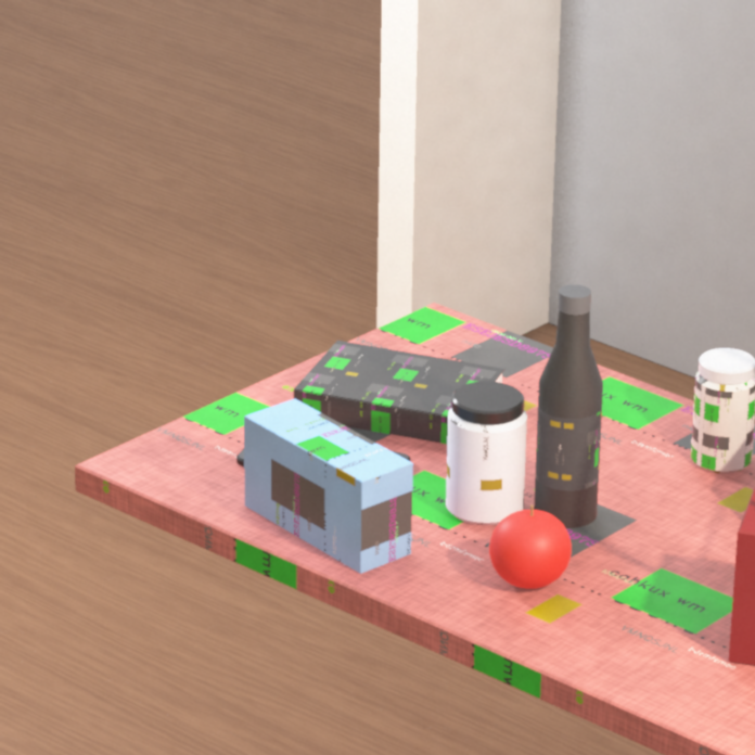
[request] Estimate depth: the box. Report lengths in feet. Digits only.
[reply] 10.3
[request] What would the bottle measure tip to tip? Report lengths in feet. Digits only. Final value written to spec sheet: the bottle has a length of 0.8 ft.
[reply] 0.8
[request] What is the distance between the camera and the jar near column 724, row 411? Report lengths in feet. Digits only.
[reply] 11.2
